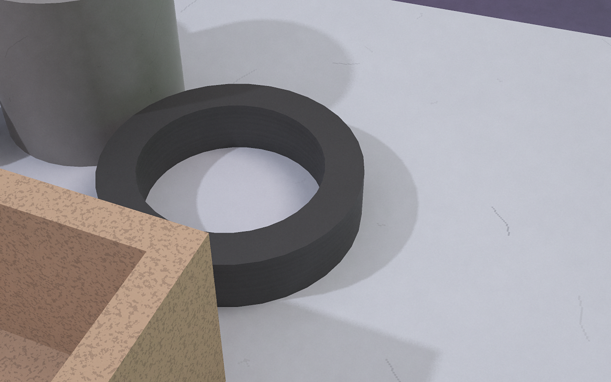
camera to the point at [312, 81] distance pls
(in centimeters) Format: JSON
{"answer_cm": 41.8}
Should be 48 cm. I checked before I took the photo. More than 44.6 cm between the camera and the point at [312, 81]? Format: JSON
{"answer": true}
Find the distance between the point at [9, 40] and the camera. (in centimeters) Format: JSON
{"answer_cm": 38}
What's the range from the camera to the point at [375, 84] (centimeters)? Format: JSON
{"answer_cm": 47.8}
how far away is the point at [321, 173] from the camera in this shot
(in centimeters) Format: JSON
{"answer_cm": 40.7}
